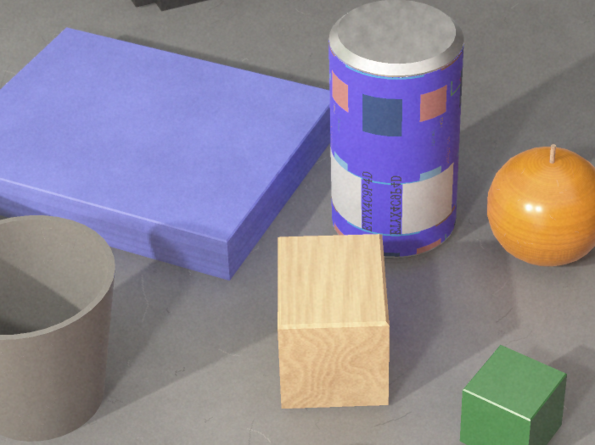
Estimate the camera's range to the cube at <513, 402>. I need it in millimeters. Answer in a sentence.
The cube at <513, 402> has a depth from the camera of 674 millimetres.
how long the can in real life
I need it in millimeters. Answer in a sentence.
The longest visible dimension of the can is 133 millimetres.
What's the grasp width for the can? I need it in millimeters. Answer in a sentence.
Width-wise, the can comes in at 64 millimetres.
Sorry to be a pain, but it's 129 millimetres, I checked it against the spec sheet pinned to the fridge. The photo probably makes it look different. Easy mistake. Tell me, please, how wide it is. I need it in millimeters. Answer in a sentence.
The can measures 129 millimetres across.
